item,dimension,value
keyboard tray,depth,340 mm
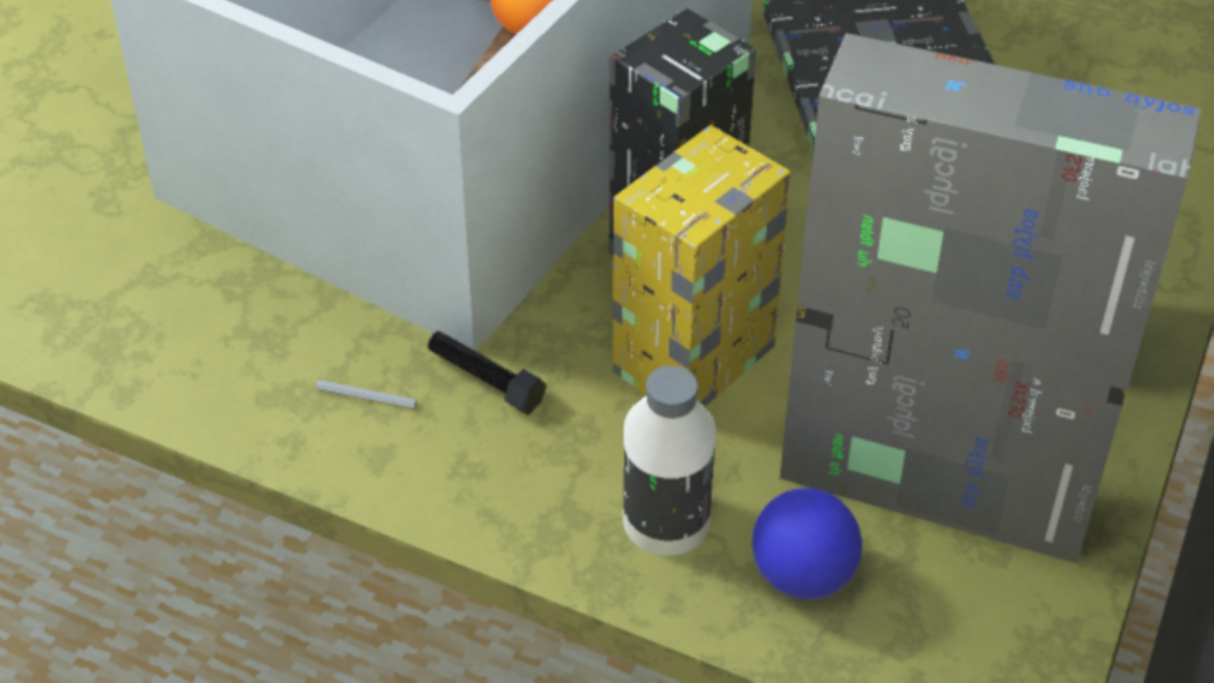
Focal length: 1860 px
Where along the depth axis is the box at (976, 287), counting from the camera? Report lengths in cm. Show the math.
Actual span ≈ 18.9 cm
Edge pixels: (803, 264), (1140, 336)
Apparent span = √((1140 - 803)² + (336 - 264)²) = 345 px
Depth = focal length × actual span / apparent span = 1860 × 18.9 / 345 = 101.9 cm
